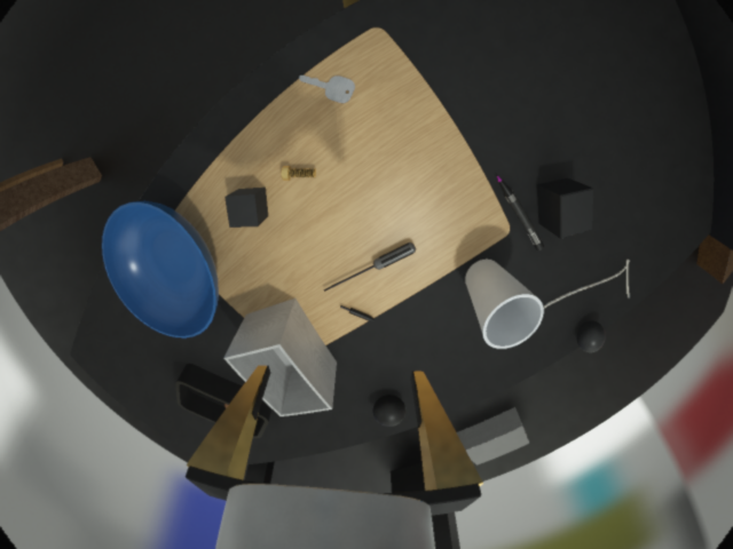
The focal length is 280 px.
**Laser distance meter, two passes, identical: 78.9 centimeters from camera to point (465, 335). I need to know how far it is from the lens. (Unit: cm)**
78.9 centimeters from the camera.

